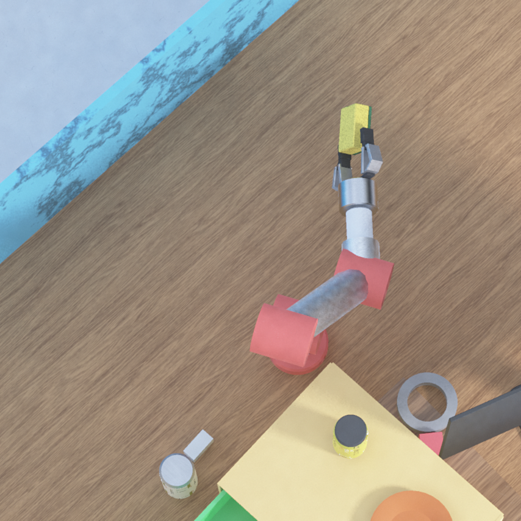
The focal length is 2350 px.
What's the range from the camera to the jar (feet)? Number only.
13.5

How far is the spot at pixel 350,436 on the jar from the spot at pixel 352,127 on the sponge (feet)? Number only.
2.1

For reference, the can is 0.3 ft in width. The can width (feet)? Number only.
0.3

